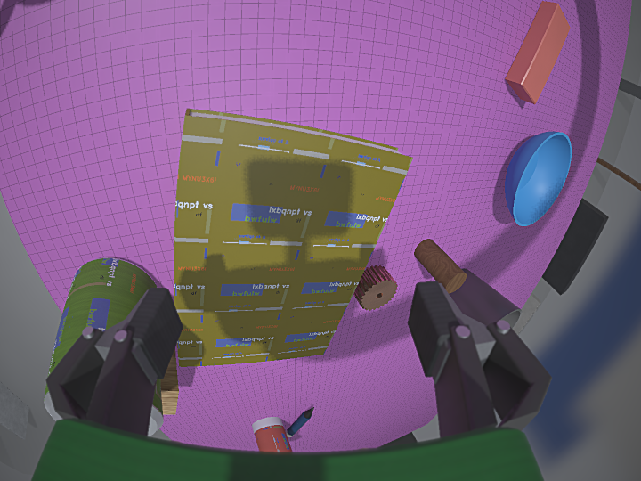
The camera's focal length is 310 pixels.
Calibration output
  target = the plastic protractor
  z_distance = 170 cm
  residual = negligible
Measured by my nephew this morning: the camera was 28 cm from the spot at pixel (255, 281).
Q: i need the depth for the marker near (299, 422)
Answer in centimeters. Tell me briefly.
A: 57.2 centimetres.
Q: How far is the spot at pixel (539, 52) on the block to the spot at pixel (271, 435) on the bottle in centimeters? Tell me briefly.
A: I get 73.5 centimetres.
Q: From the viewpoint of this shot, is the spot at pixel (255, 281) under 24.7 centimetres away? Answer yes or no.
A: no
